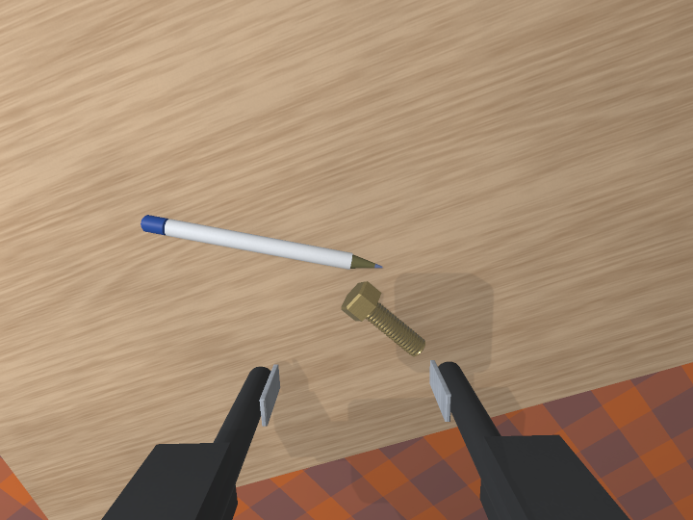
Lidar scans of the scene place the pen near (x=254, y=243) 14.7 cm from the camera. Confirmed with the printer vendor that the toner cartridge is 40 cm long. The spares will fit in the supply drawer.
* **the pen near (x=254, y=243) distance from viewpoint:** 14.7 cm
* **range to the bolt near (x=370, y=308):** 14.6 cm
